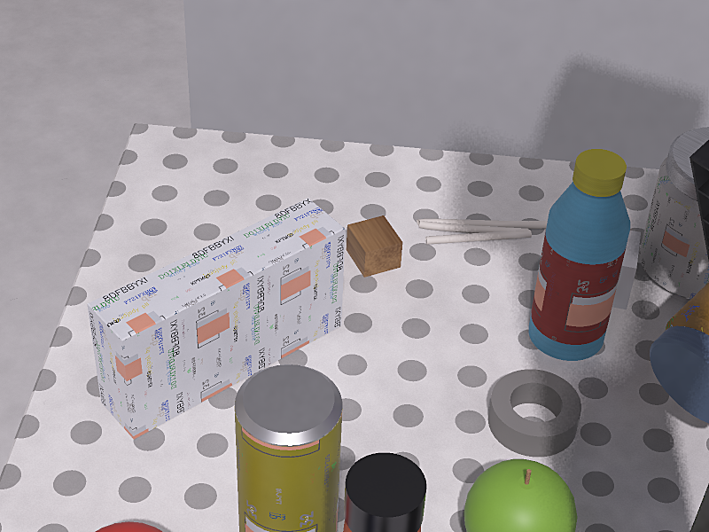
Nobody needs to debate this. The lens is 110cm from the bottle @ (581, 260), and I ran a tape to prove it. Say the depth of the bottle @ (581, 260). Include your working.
Depth = 110.0 cm (given)
Answer: 110.0 cm
